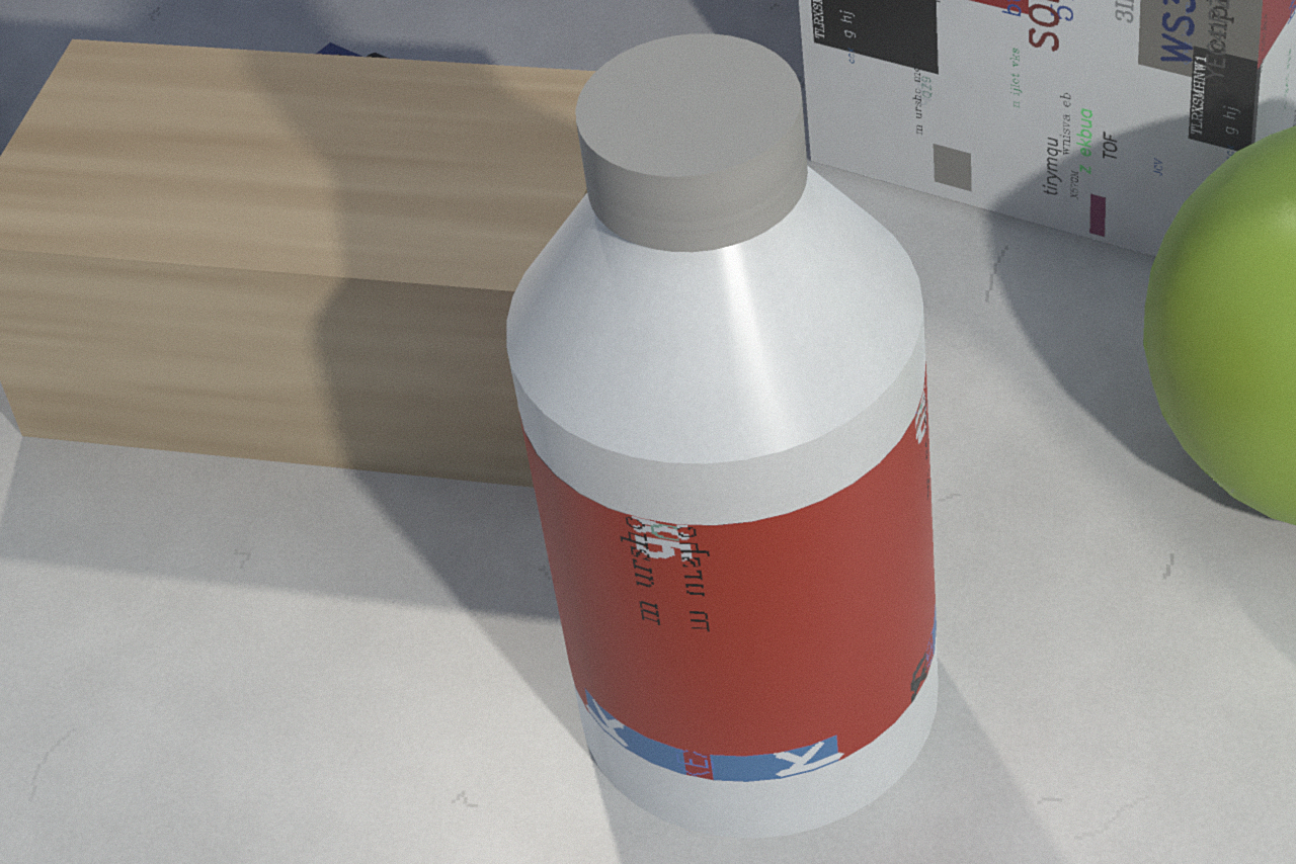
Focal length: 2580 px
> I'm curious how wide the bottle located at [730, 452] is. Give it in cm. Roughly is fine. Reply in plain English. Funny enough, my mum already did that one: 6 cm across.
Measured across, the bottle located at [730, 452] comes to 6 cm.
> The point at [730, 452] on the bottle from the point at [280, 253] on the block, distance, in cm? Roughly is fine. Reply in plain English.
Taking depth into account, the point at [730, 452] on the bottle and the point at [280, 253] on the block are 13 cm apart.
